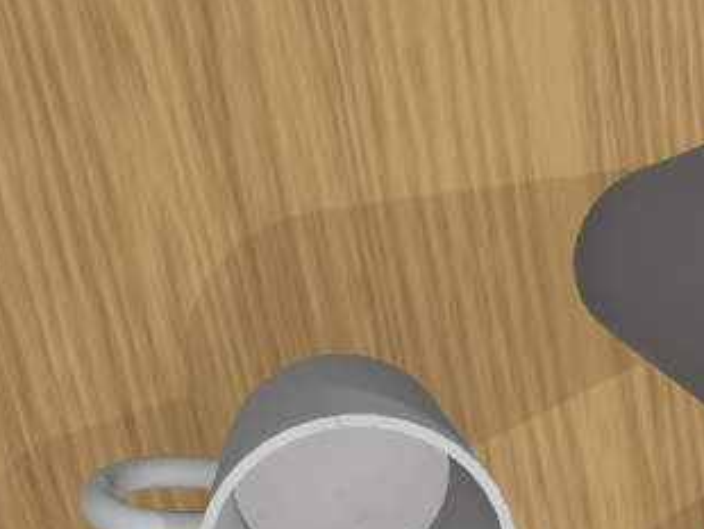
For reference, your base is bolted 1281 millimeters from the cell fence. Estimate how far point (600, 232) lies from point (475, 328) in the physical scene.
50 millimeters
